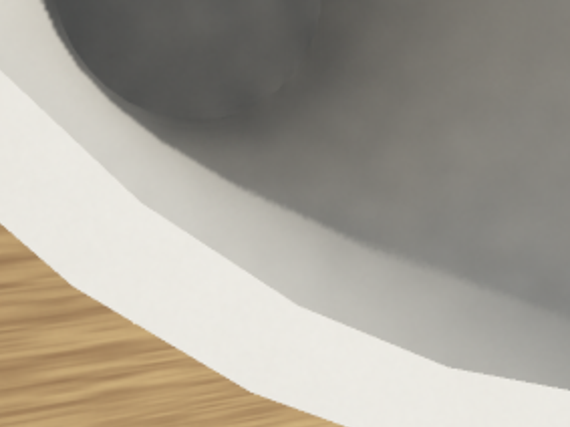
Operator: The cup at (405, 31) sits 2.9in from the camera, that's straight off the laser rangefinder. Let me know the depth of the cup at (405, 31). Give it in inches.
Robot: 2.9in
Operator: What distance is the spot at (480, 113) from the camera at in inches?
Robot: 2.2in
